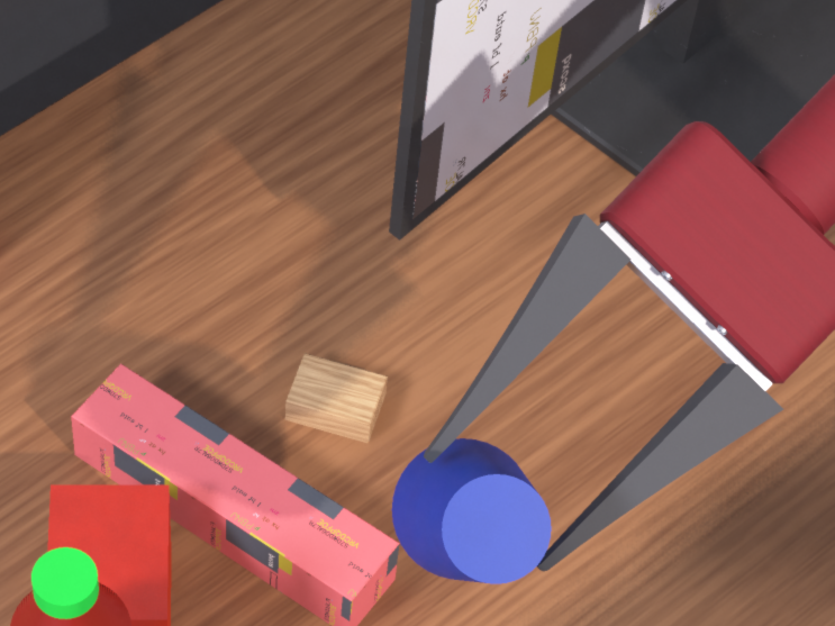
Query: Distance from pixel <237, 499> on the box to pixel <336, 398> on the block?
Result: 0.1 metres.
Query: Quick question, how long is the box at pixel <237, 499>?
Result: 0.19 metres.
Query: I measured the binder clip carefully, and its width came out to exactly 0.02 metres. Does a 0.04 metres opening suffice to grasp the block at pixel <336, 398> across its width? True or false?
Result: False.
